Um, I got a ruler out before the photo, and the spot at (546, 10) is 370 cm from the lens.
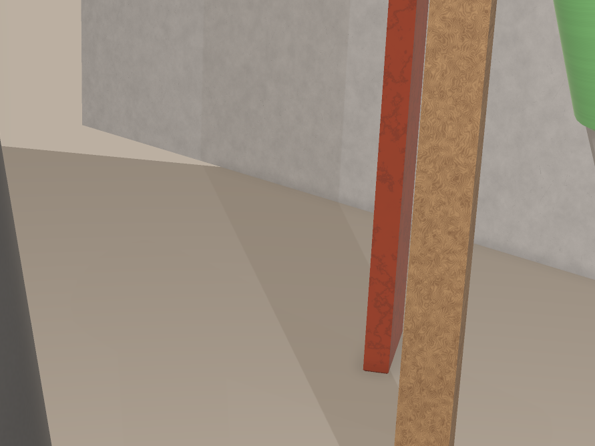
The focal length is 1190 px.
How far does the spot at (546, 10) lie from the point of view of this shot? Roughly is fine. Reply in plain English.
370 cm from the camera.
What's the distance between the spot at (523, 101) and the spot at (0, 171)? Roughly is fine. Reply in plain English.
370 cm
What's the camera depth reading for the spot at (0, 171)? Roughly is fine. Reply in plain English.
Depth: 22 cm.
